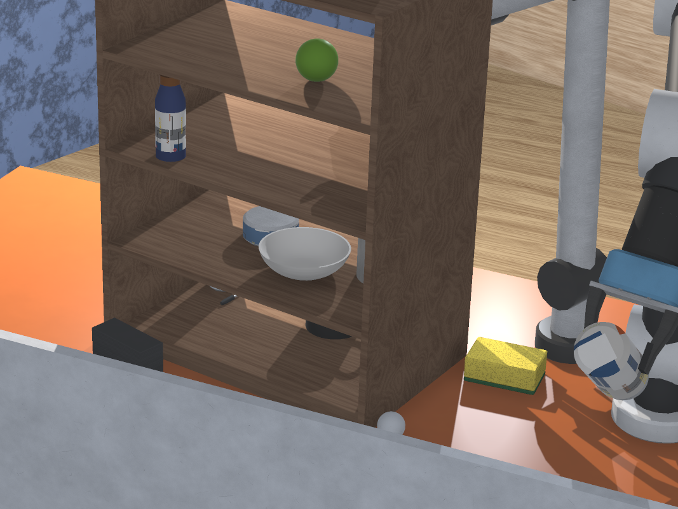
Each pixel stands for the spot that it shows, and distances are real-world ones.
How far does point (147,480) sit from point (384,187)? A straight line from point (384,187) to point (147,480) would be 52cm long.
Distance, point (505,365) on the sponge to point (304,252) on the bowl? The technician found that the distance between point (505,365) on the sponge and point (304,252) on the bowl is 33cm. The straight-line distance between point (505,365) on the sponge and point (304,252) on the bowl is 33cm.
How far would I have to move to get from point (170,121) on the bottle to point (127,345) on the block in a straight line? The vector from point (170,121) on the bottle to point (127,345) on the block has a length of 33cm.
